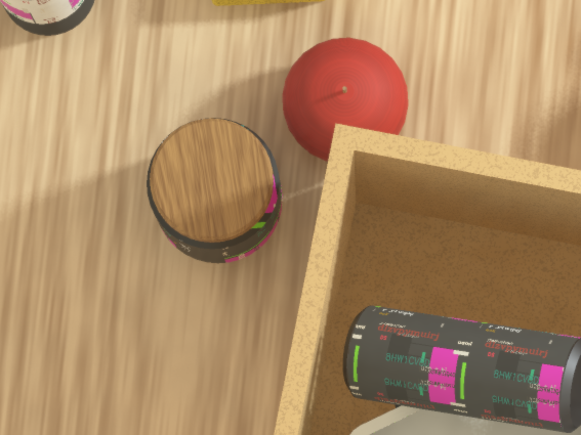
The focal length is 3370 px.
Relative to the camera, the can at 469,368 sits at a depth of 185 cm.
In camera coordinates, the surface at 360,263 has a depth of 207 cm.
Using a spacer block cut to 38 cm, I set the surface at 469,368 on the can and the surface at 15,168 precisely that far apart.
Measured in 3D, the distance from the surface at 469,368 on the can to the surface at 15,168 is 38 cm.
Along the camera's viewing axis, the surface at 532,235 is 208 cm out.
